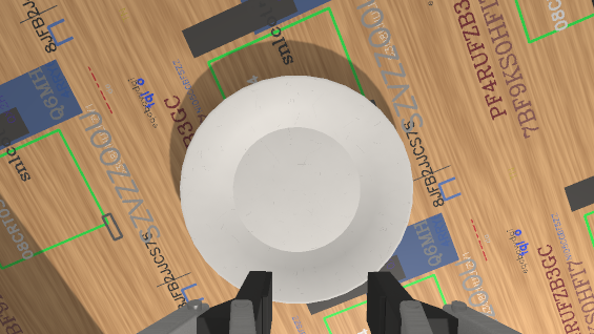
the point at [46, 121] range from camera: 39.5 centimetres
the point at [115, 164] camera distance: 40.1 centimetres
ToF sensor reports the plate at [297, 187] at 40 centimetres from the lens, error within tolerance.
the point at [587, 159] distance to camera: 39.8 centimetres
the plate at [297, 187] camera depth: 40 centimetres
